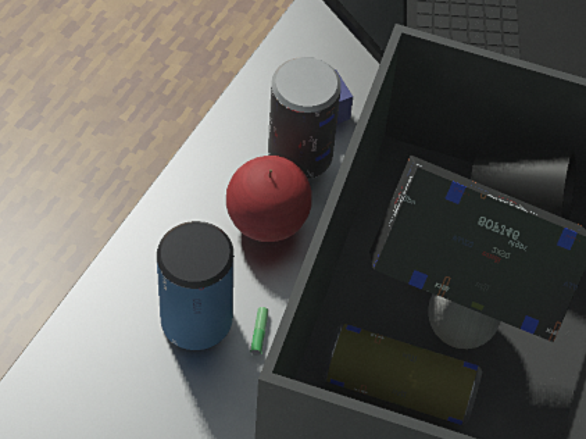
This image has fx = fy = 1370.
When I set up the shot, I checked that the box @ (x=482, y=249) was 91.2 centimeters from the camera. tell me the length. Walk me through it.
Depth ≈ 91.2 cm (your figure)
Endpoints: (388, 210), (576, 288)
Size in pixels = √((576 − 388)² + (288 − 210)²) = 204 px
Real size = depth × size in pixels / focal length = 91.2 × 204 / 1370 = 13.6 cm
